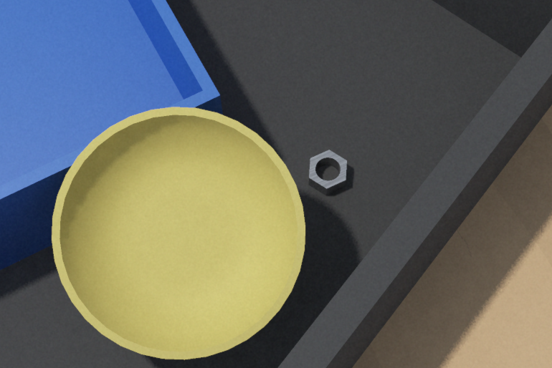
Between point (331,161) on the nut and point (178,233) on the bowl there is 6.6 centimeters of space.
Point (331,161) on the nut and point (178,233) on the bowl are 6.6 centimeters apart.
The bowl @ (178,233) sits 34.1 centimeters from the camera.
